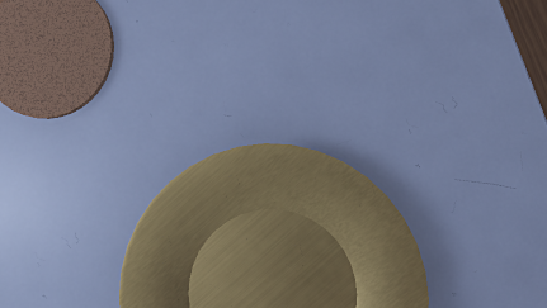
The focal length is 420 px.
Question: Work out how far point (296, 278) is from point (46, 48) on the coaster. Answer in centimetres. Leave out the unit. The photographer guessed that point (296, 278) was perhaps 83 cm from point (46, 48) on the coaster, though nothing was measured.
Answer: 23.4

